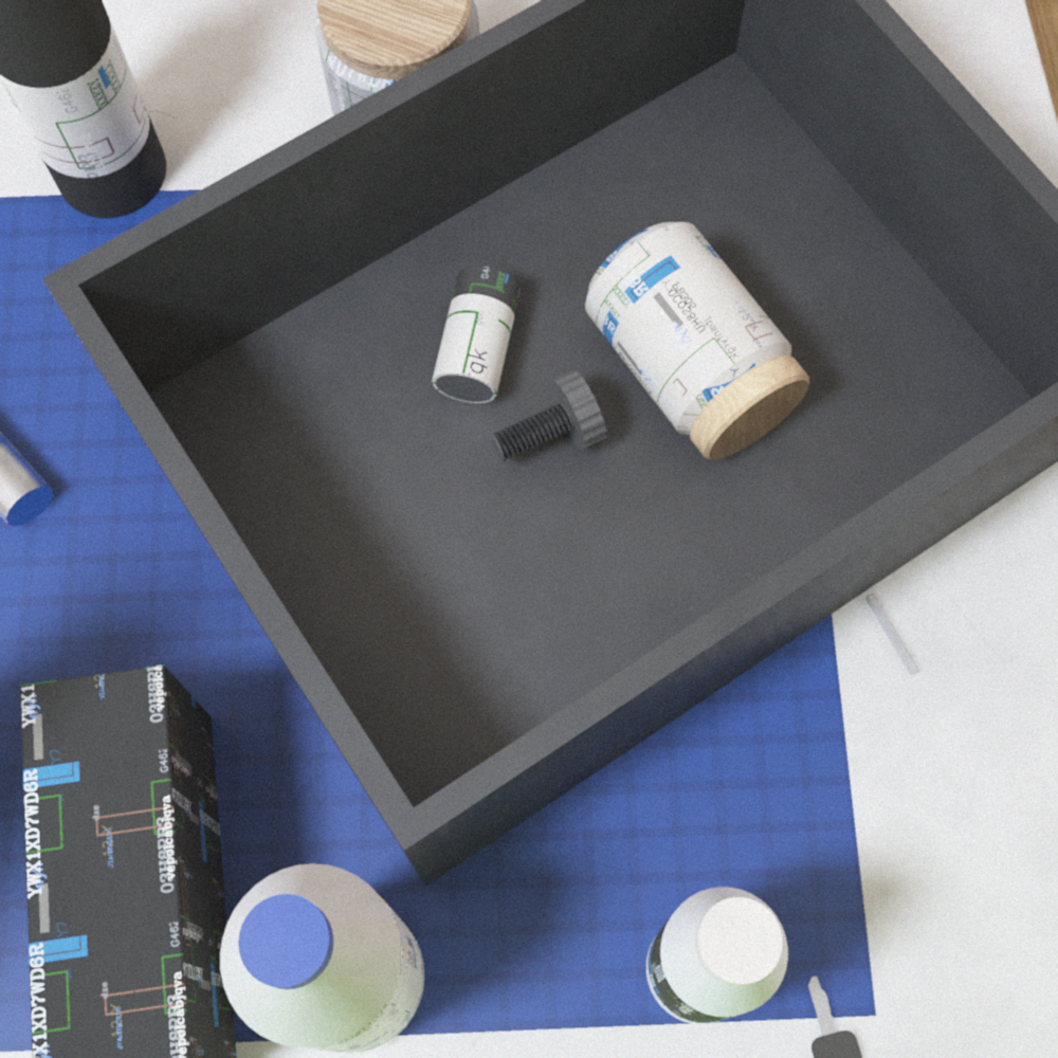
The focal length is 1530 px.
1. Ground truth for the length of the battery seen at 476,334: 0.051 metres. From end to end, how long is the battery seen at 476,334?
0.051 metres end to end.
